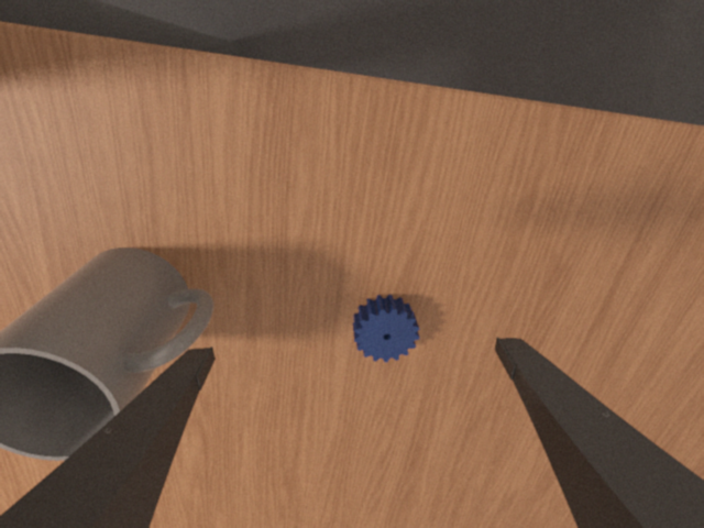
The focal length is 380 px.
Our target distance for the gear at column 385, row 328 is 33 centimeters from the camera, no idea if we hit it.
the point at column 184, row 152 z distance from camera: 24.2 centimeters
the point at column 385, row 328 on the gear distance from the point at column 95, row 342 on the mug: 18.2 centimeters
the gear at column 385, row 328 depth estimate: 28.7 centimeters
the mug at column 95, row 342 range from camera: 19.2 centimeters
